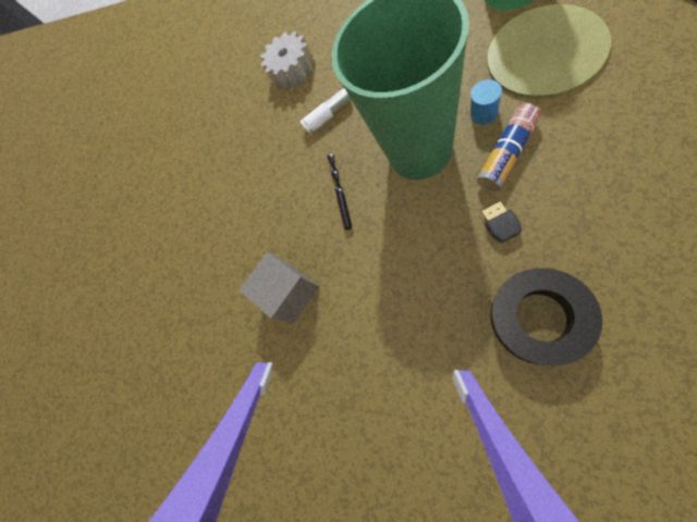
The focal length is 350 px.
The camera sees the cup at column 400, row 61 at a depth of 23.8 cm.
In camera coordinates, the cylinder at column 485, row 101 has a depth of 25.9 cm.
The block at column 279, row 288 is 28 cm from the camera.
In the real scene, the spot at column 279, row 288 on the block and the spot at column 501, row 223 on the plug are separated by 18.3 cm, point to point.
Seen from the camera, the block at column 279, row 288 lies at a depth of 28 cm.
